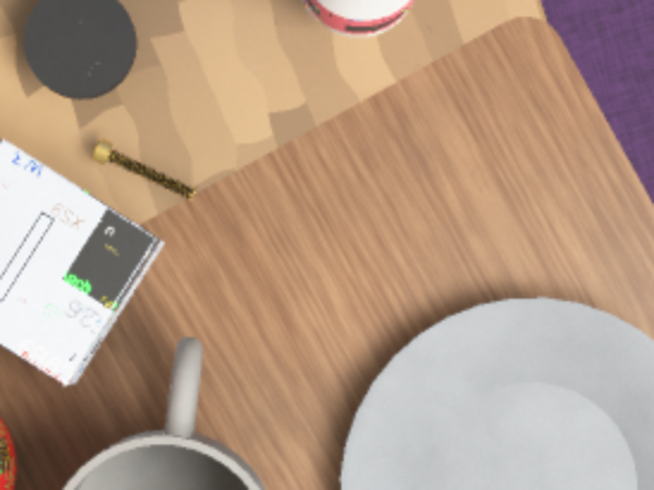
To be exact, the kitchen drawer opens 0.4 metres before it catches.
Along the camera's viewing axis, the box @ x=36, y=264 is 1.3 metres out.
